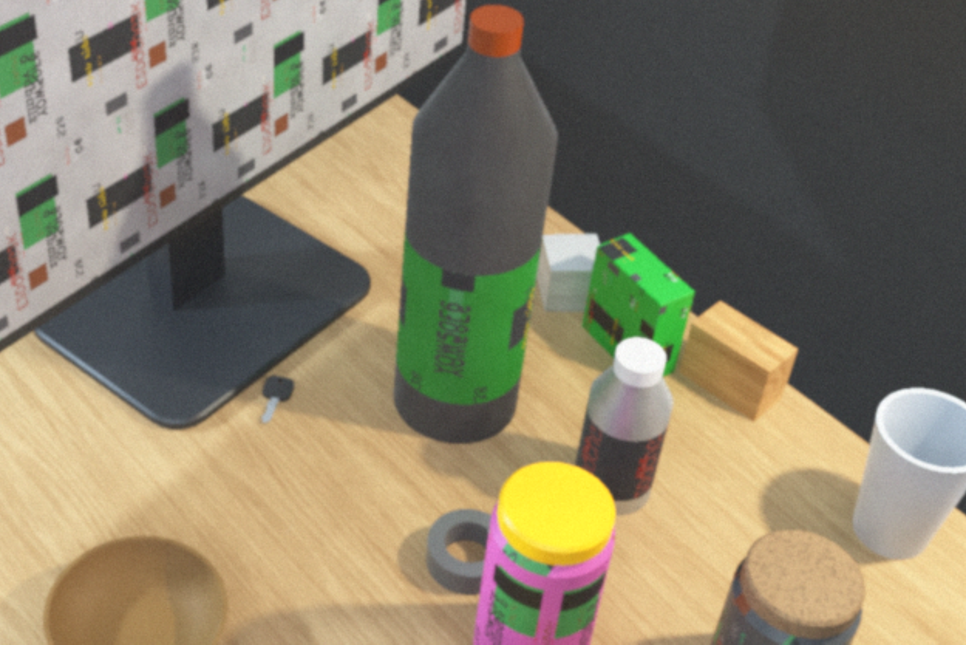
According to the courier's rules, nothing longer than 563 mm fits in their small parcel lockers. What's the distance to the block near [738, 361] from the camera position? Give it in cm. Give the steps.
Real span: about 7.5 cm
Endpoints: (690, 332), (783, 390)
Apparent span = sqrt((783 - 690)^2 + (390 - 332)^2) = 110 px
Focal length: about 1430 px
Depth = focal length * real span / apparent span = 1430 * 7.5 / 110 = 97.5 cm
